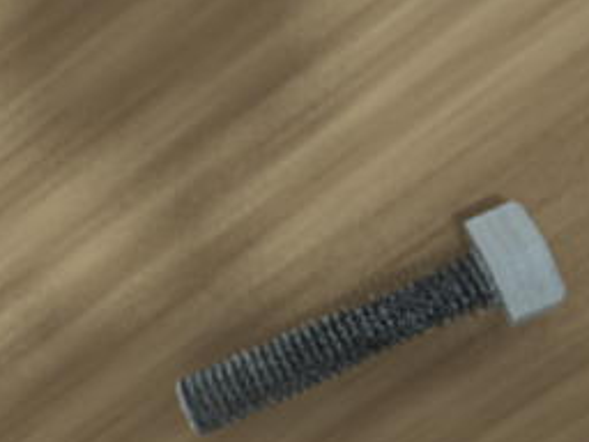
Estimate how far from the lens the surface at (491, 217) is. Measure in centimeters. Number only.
15.3
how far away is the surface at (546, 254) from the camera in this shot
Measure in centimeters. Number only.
14.8
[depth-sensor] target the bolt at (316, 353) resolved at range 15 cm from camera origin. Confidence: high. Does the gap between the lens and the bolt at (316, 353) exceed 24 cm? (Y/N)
N
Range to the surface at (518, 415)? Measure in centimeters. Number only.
16.6
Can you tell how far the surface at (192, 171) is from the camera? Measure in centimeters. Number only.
15.4
